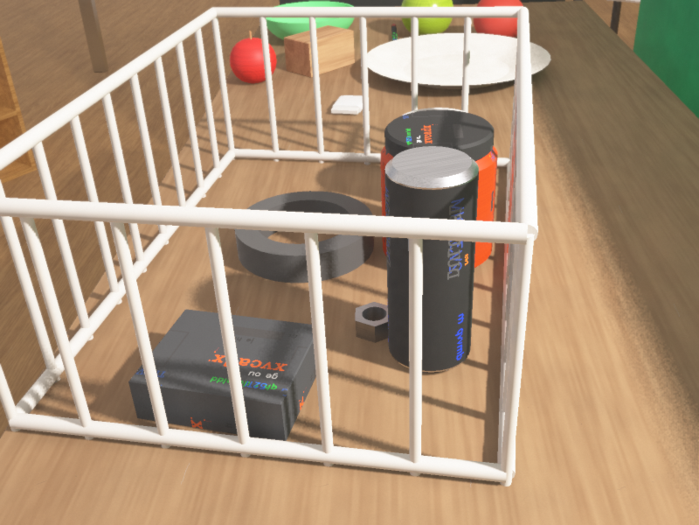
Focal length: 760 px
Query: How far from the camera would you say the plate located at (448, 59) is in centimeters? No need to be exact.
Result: ~105 centimetres
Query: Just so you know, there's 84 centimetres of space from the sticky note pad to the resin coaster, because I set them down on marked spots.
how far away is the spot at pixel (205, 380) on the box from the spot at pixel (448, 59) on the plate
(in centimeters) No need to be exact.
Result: ~74 centimetres
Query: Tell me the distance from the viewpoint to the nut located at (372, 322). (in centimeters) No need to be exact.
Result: ~51 centimetres
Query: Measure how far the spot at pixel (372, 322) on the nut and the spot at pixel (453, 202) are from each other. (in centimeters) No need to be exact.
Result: ~12 centimetres
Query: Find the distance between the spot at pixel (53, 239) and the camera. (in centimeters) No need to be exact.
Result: ~202 centimetres
